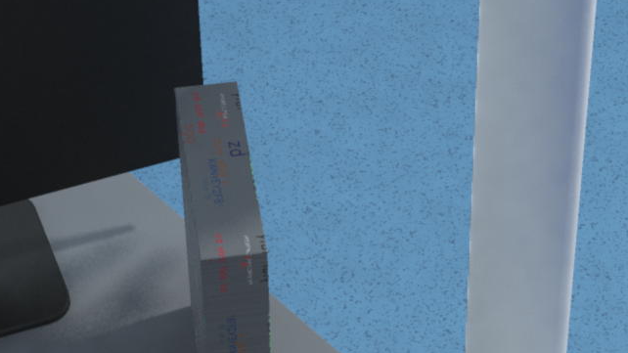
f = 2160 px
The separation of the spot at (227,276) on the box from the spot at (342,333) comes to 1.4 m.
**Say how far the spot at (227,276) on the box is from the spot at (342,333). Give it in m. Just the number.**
1.4

